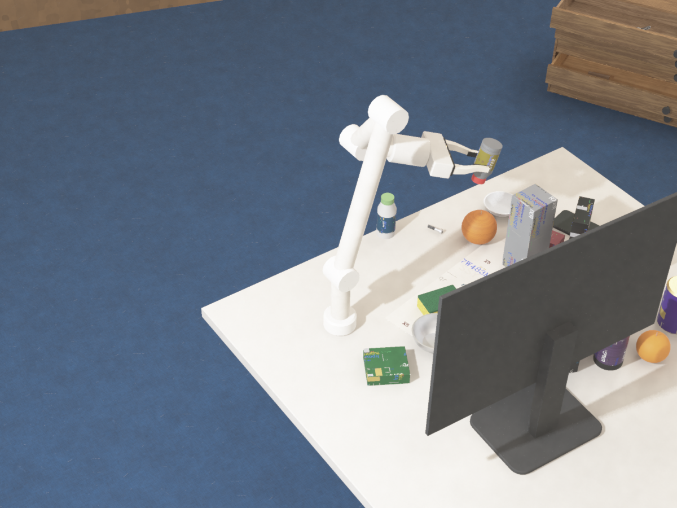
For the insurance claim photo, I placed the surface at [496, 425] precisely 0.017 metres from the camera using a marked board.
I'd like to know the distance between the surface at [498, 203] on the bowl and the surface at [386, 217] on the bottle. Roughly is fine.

approx. 0.3 metres

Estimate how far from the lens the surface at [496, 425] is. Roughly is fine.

That 0.017 metres doesn't fit this picture. I'd estimate 2.3 metres.

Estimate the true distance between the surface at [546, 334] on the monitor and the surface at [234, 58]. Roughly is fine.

approx. 2.6 metres

